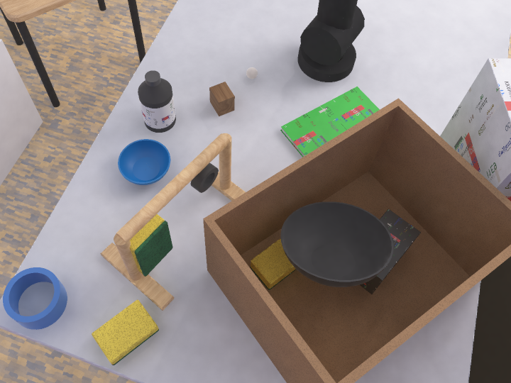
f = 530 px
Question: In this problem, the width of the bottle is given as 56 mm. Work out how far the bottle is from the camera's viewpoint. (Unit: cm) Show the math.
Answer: Real size ≈ 5.6 cm (as stated)
Edge pixels: (141, 104), (173, 98)
Size in pixels = √((173 - 141)² + (104 - 98)²) = 33 px
Distance from the camera = focal length × real size / size in pixels = 530 × 5.6 / 33 = 89.9 cm
